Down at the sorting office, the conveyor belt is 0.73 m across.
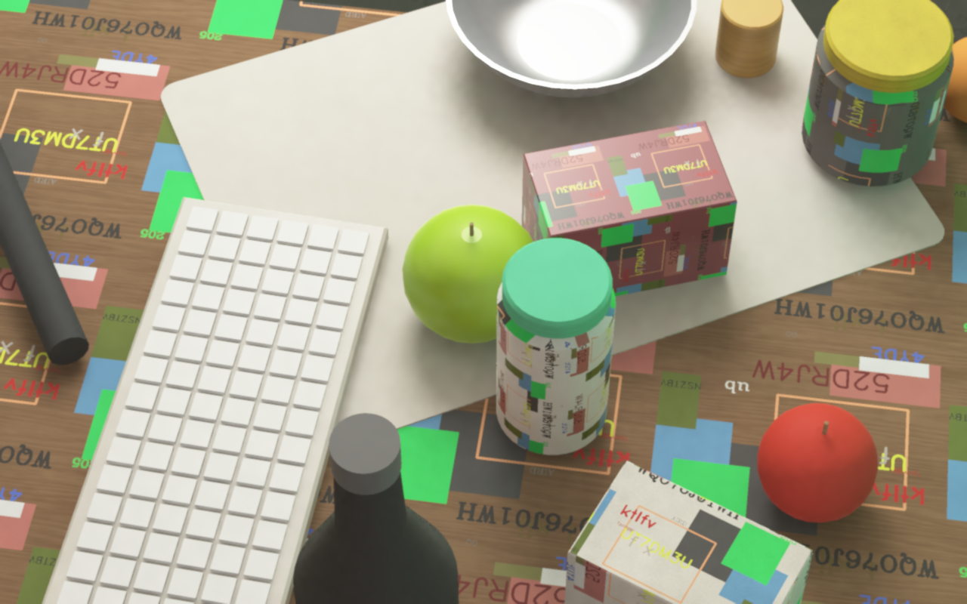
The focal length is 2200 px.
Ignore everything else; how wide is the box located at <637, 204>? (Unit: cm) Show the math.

Depth ≈ 130.3 cm
Opposite edges: (529, 232), (734, 194)
Apparent size = √((734 - 529)² + (232 - 194)²) = 208 px
Real size = depth · apparent size / focal length = 130.3 · 208 / 2200 = 12.3 cm
